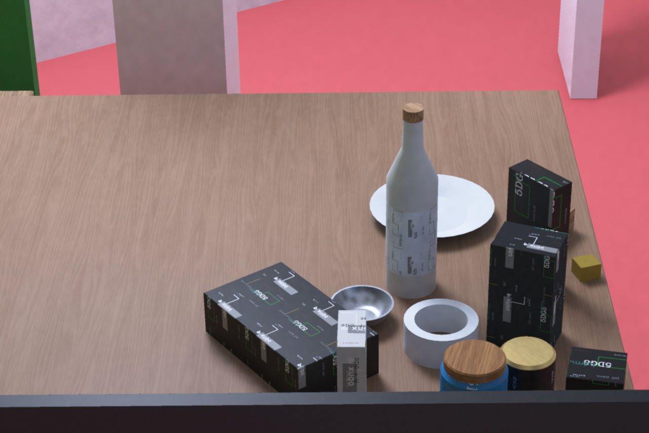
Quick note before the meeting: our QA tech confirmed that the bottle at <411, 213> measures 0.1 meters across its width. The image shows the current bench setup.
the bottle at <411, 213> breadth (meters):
0.1
